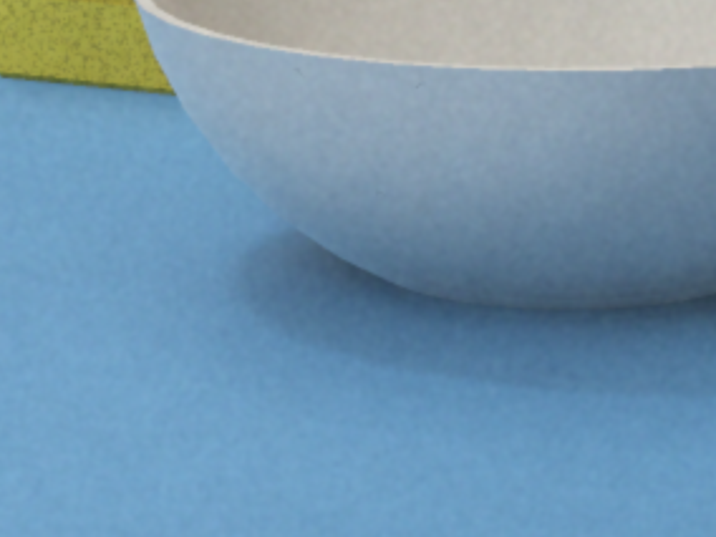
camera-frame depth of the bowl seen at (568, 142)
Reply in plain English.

Approximately 925 mm.

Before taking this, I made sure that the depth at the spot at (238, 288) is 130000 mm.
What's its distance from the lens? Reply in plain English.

130000 mm can't be right. It looks like about 1000 mm.

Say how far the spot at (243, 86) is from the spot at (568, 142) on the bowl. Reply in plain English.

I get 72 mm.

